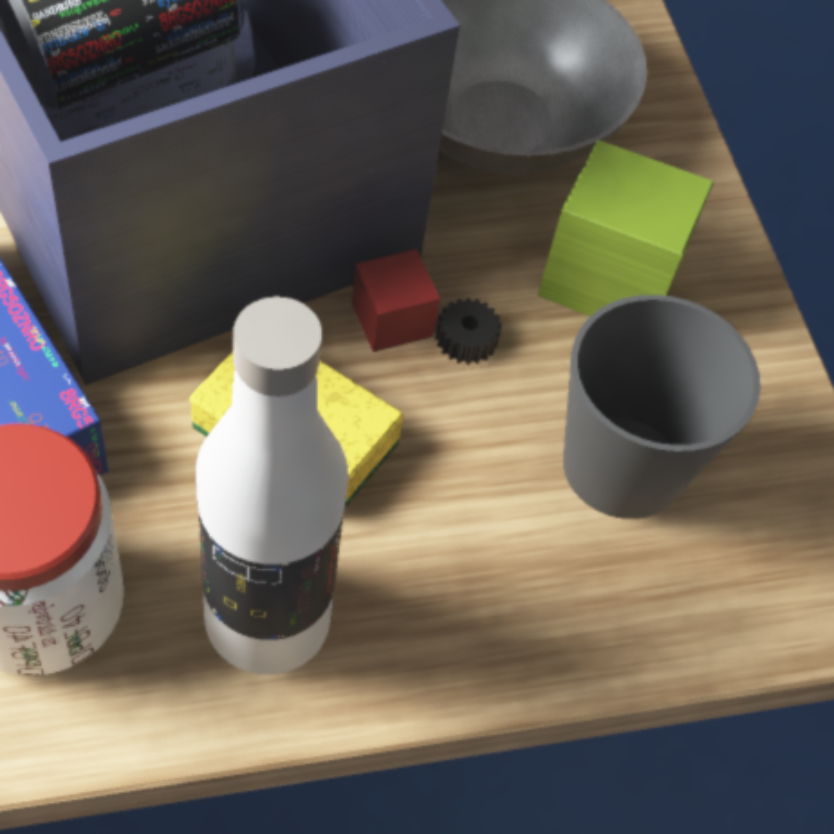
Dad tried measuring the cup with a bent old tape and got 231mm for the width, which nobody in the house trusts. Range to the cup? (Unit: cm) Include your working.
Real size ~ 10.5 cm
Opposite edges: (567, 476), (719, 317)
Apparent size = sqrt((719 - 567)**2 + (476 - 317)**2) = 220 px
Focal length ~ 1440 px
Distance from the camera = focal length * real size / apparent size = 1440 * 10.5 / 220 = 68.7 cm
